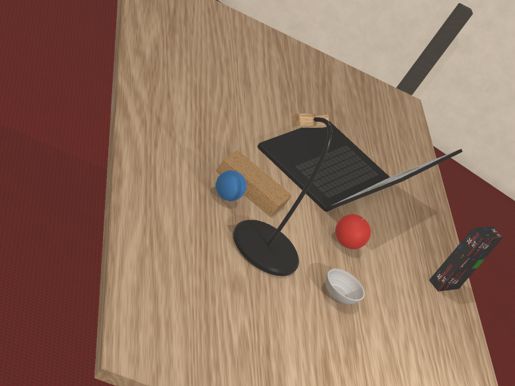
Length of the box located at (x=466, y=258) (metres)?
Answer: ~0.19m
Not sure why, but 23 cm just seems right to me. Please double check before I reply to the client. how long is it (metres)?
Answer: ~0.19m
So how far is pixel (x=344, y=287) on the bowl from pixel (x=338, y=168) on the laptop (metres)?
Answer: ~0.46m
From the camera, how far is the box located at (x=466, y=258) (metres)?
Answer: ~3.02m
